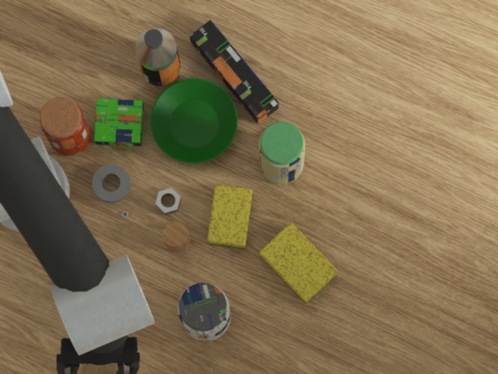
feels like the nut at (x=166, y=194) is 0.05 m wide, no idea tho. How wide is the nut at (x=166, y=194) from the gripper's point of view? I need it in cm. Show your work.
Distance ≈ 272.2 cm
Edges: (155, 205), (180, 198)
Size in pixels = √((180 − 155)² + (205 − 198)²) = 26 px
Focal length ≈ 1610 px
Actual size = distance × size in pixels ÷ focal length = 272.2 × 26 ÷ 1610 = 4.4 cm
